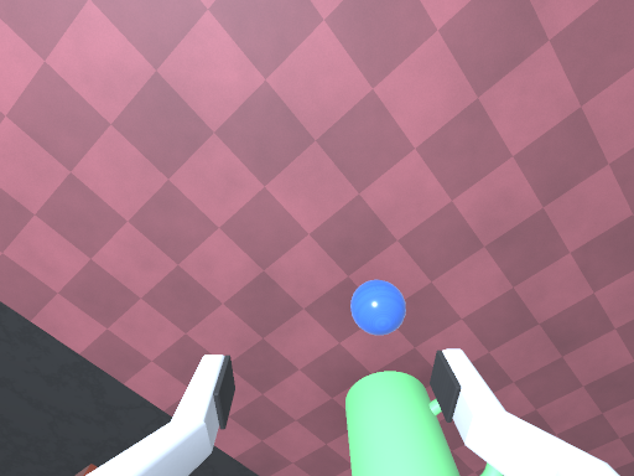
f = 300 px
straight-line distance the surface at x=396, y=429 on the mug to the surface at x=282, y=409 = 0.117 metres
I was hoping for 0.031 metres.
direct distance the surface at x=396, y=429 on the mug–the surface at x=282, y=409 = 0.117 metres
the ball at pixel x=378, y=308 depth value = 0.201 metres
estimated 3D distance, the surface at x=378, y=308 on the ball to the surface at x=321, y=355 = 0.092 metres
